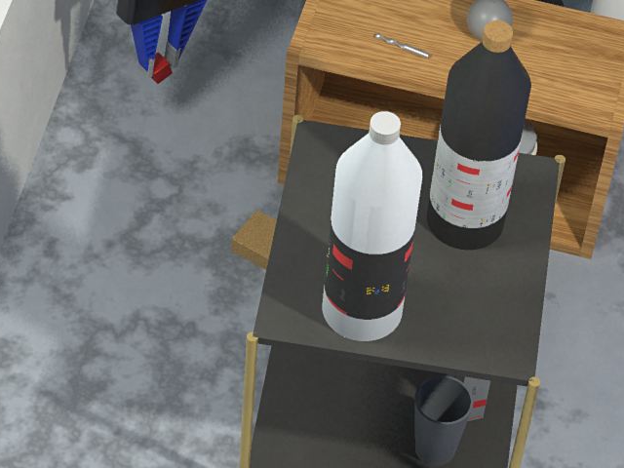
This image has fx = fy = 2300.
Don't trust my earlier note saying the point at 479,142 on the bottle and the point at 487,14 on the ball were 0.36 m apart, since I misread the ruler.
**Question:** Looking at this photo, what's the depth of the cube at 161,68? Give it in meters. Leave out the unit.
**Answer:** 2.94

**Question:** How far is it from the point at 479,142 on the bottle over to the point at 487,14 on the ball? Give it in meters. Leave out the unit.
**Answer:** 0.42

